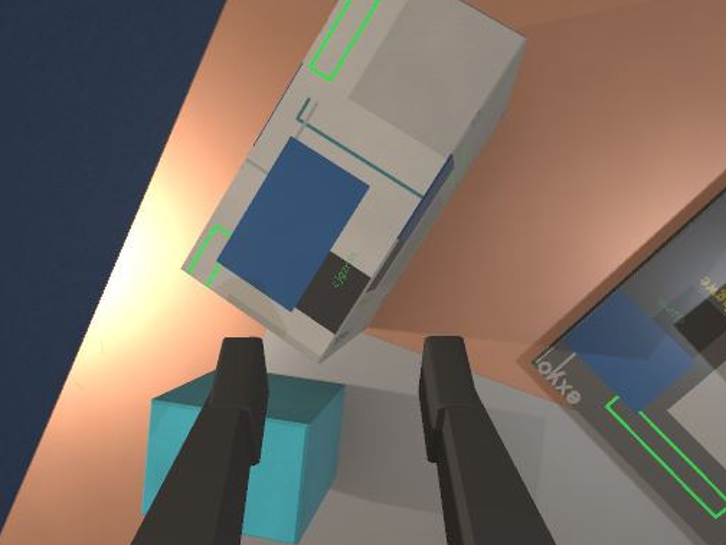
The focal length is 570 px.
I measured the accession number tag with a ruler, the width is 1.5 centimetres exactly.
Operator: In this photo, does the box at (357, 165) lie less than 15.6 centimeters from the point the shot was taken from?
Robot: no
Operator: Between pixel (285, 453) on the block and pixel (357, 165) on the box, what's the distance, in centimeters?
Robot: approx. 11.5 centimeters
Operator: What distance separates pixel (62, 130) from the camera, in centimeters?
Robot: approx. 129.8 centimeters
